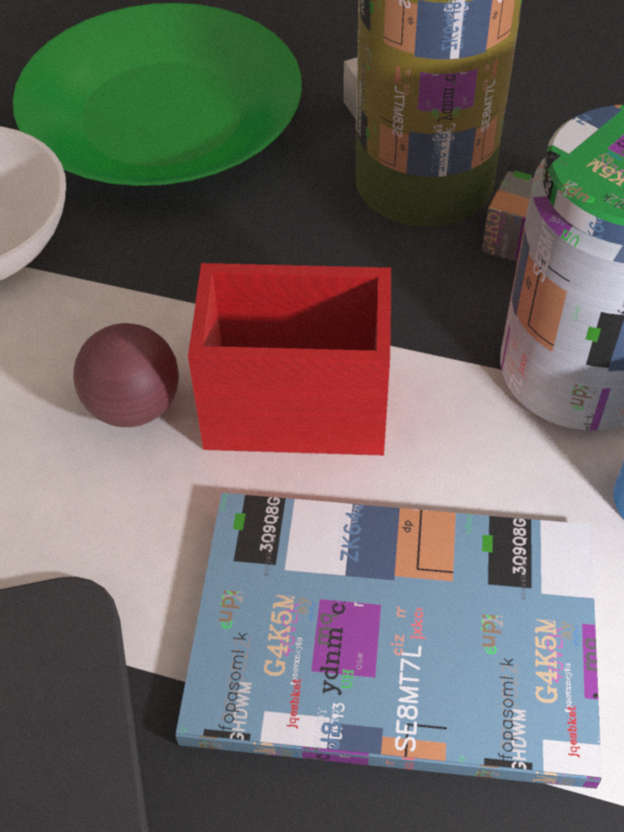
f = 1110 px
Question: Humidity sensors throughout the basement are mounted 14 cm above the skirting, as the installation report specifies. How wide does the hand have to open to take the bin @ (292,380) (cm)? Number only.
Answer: 9

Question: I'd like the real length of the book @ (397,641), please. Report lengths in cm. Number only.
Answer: 18

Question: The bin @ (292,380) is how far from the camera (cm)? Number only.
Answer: 53

